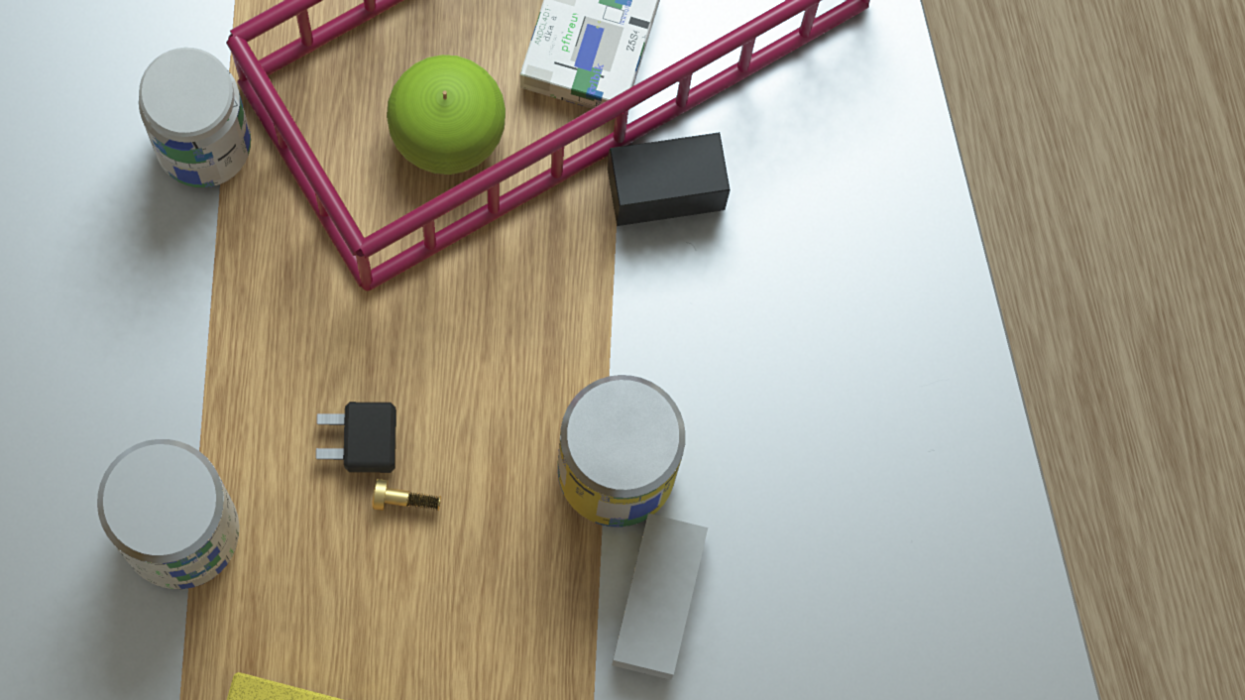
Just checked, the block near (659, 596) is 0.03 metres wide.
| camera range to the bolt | 1.44 metres |
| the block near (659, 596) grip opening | 0.03 metres |
